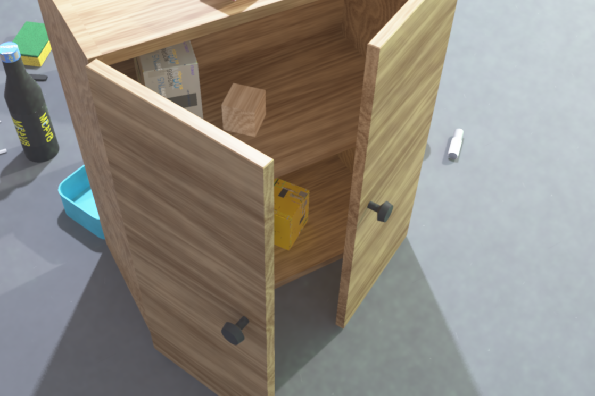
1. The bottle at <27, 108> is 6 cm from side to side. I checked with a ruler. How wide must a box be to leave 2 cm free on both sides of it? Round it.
It works out to 10 cm.
